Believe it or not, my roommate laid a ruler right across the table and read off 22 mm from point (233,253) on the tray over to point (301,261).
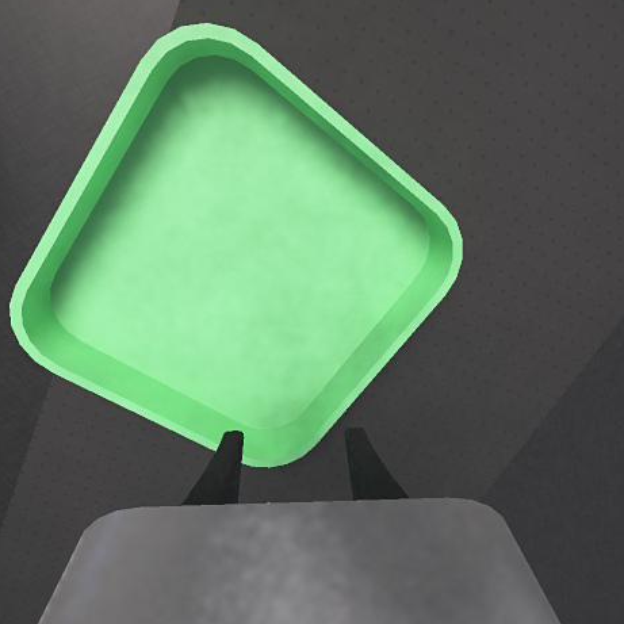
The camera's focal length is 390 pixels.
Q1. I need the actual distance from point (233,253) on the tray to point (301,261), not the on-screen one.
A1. 22 mm.

